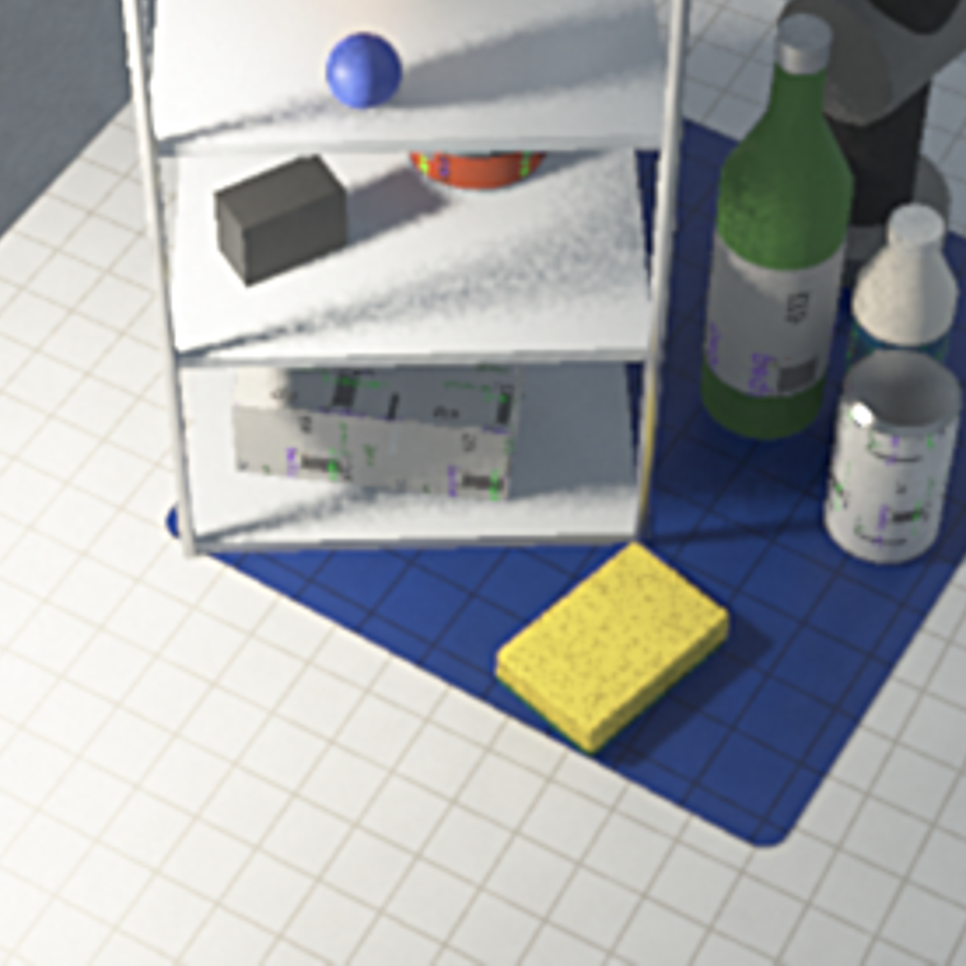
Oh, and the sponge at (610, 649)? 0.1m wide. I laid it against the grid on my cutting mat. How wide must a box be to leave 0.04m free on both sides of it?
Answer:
It works out to 0.18m.
